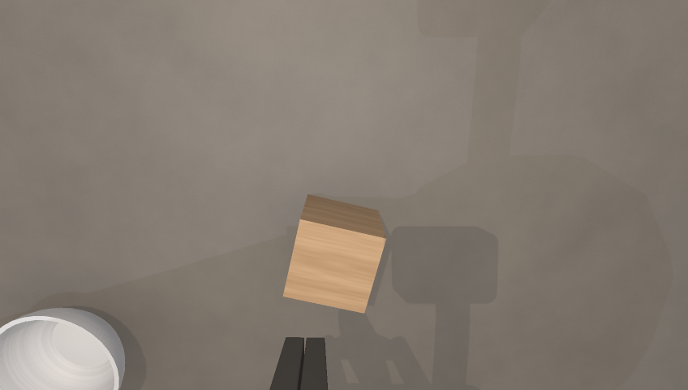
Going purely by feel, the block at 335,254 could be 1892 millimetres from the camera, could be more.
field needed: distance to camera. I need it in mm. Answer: Maybe 212 millimetres.
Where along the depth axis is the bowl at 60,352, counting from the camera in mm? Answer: I'd estimate 282 millimetres.
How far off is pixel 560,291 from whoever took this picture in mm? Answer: 275 millimetres from the camera.
